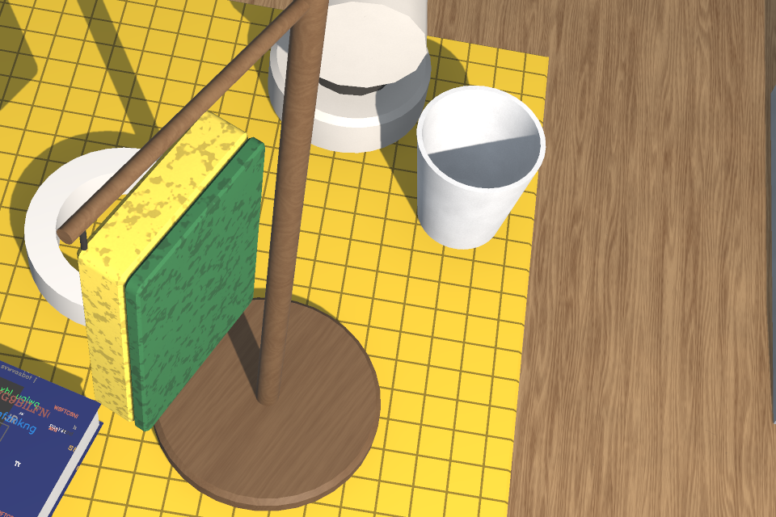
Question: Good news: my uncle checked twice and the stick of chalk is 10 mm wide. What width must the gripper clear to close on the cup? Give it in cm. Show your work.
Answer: Depth ≈ 83.1 cm
Edge pixels: (417, 167), (538, 167)
Span in pixels = 538 - 417 = 121 px
Focal length ≈ 1470 px
True span = depth * span in pixels / focal length = 83.1 * 121 / 1470 = 6.8 cm
